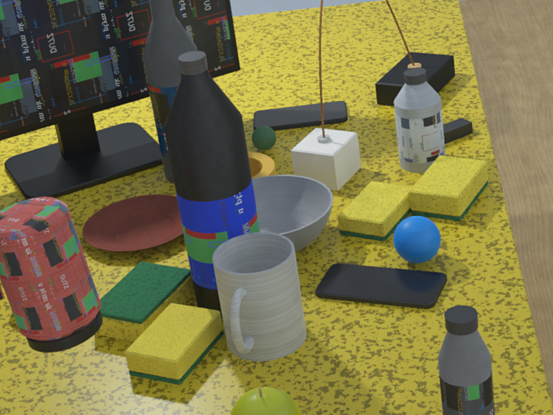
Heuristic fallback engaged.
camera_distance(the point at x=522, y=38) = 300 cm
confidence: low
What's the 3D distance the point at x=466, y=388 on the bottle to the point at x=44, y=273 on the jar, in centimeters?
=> 41.9 cm
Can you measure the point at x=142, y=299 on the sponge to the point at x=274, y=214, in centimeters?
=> 26 cm
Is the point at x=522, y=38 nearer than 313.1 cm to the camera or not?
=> No
